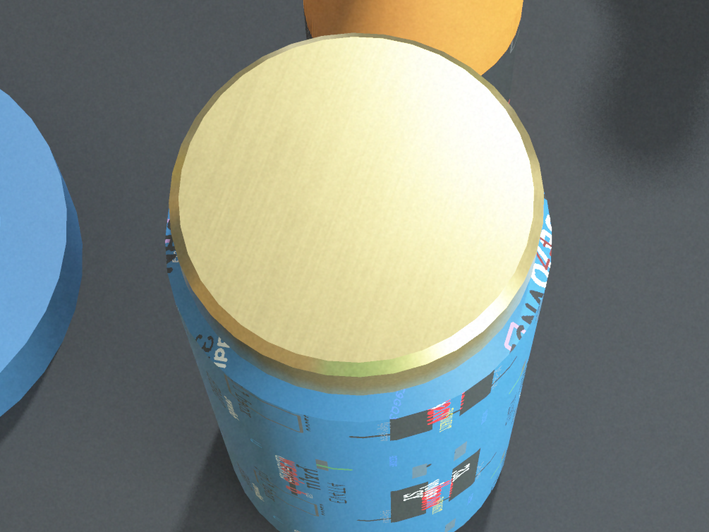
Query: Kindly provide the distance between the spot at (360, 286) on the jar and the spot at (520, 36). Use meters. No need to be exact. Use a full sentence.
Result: The segment joining the spot at (360, 286) on the jar and the spot at (520, 36) has a length of 0.21 metres.
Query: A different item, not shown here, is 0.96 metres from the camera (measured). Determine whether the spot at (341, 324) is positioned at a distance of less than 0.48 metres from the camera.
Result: Yes.
